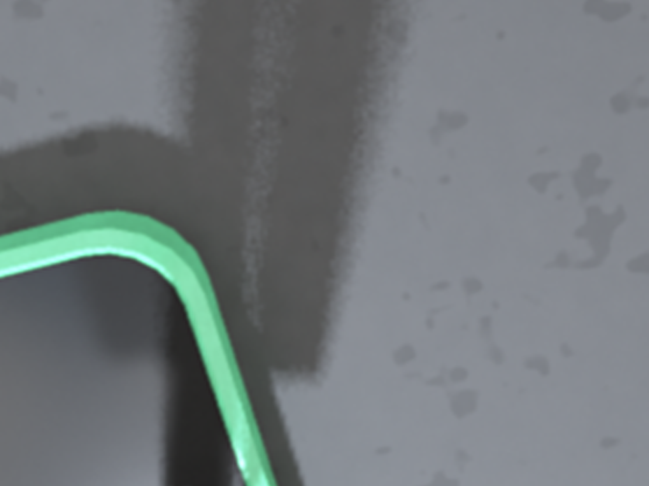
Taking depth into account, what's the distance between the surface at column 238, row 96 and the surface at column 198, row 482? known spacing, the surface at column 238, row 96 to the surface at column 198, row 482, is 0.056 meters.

0.056 meters

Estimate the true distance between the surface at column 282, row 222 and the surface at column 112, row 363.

0.031 meters

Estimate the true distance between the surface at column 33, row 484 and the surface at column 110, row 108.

0.056 meters

